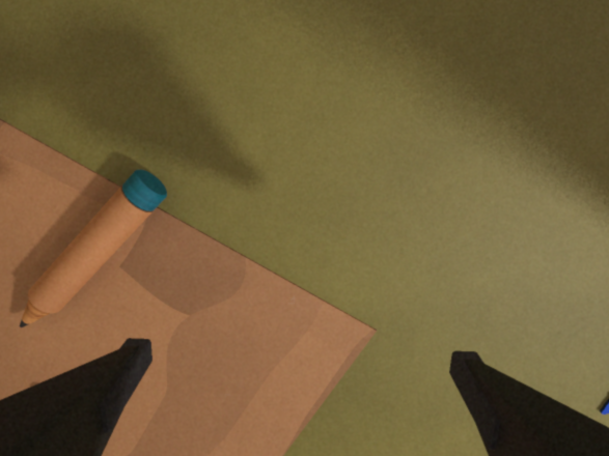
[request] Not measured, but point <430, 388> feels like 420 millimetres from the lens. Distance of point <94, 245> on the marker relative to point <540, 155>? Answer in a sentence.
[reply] Measured in 3D, the distance from point <94, 245> on the marker to point <540, 155> is 200 millimetres.
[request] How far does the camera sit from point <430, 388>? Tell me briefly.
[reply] Measured from the camera, point <430, 388> is 234 millimetres away.
